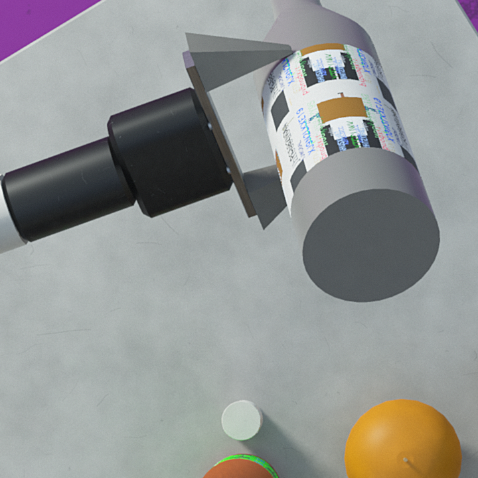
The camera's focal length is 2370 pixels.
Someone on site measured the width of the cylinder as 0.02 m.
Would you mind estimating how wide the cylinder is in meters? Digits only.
0.02

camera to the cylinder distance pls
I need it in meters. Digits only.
1.17

